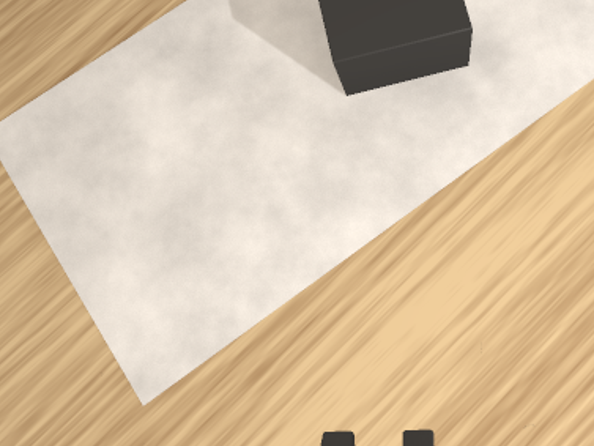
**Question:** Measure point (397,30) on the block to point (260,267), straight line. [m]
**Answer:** 0.202m

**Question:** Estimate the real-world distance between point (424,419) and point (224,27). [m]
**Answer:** 0.353m

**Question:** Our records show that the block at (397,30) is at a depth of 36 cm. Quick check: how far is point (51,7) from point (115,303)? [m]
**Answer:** 0.265m

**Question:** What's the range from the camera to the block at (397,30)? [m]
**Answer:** 0.36m

